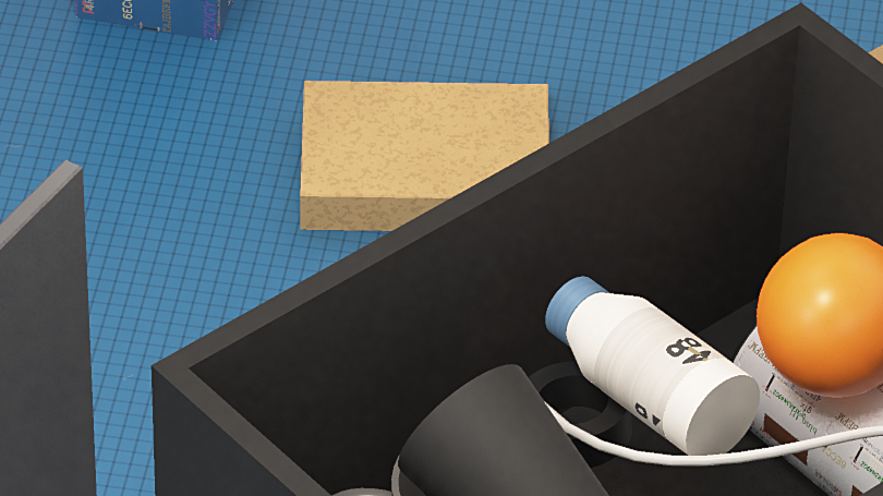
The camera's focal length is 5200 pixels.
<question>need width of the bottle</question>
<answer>The bottle: about 0.04 m.</answer>
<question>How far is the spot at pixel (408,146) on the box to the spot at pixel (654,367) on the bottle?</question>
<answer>That's roughly 0.32 m.</answer>
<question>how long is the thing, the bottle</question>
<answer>around 0.11 m</answer>
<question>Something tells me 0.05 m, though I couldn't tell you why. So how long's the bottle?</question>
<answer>Around 0.11 m long.</answer>
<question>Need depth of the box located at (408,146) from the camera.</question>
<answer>2.55 m from the camera.</answer>
